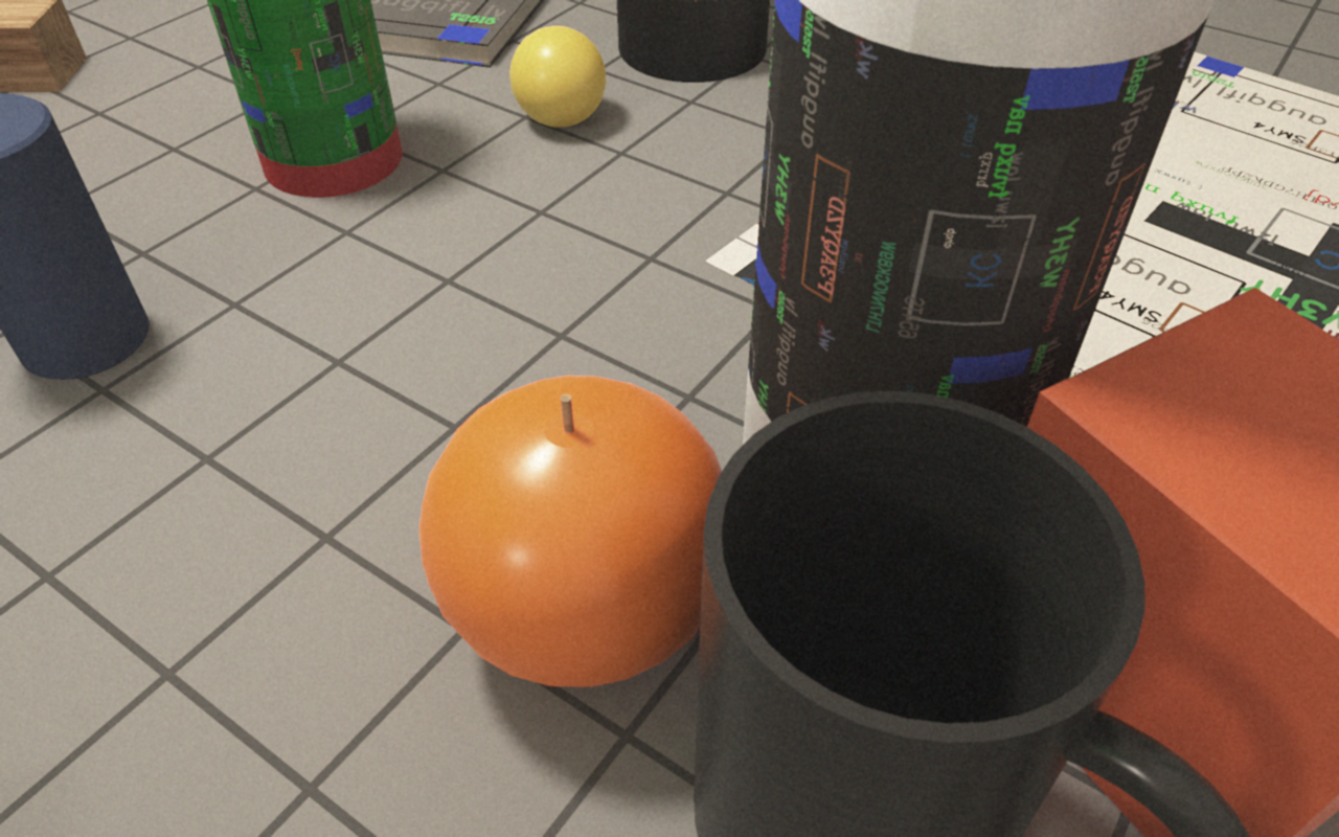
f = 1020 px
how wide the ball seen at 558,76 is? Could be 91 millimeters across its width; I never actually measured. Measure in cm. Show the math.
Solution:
Distance: about 44.5 cm
Edges: (511, 76), (605, 76)
Size in the image = 605 - 511 = 94 px
Physical size = distance * size in the image / focal length = 44.5 * 94 / 1020 = 4.1 cm
